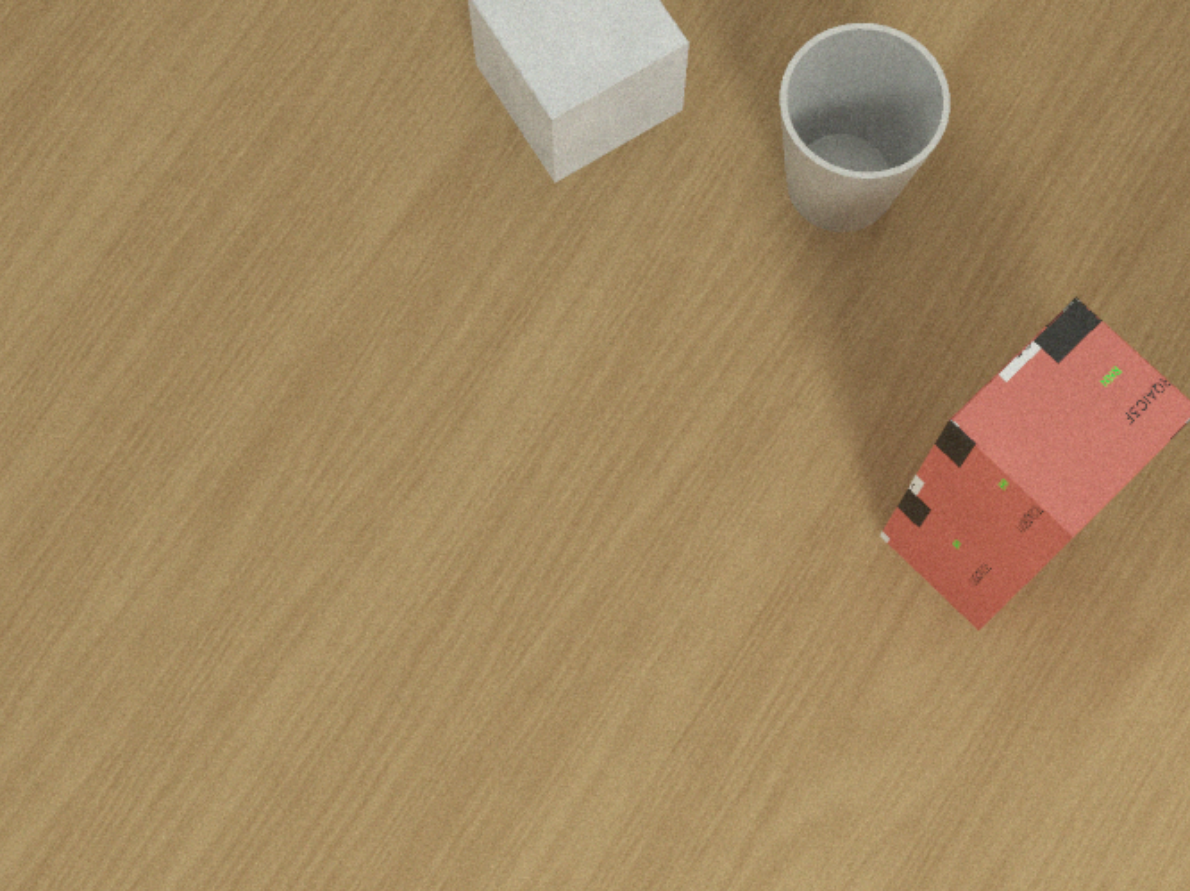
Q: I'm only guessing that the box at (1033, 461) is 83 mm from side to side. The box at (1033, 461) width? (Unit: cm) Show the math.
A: Depth ≈ 70.0 cm
Opposite edges: (968, 401), (1088, 521)
Apparent span = √((1088 − 968)² + (521 − 401)²) = 170 px
Focal length ≈ 1850 px
Actual span = depth × apparent span / focal length = 70.0 × 170 / 1850 = 6.4 cm
